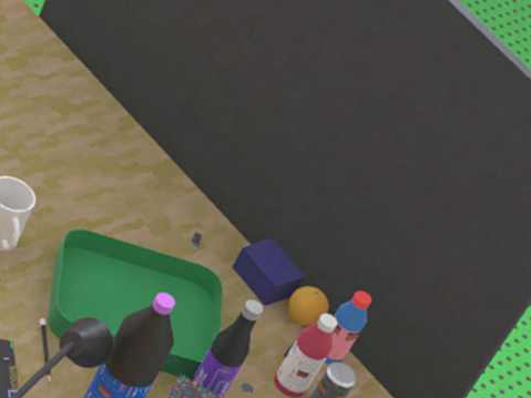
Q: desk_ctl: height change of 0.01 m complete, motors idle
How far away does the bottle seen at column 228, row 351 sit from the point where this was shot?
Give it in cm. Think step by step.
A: Real span ≈ 5.9 cm
Opposite edges: (216, 336), (248, 354)
Apparent span = √((248 − 216)² + (354 − 336)²) = 37 px
Focal length ≈ 2360 px
Depth = focal length × real span / apparent span = 2360 × 5.9 / 37 = 376.3 cm
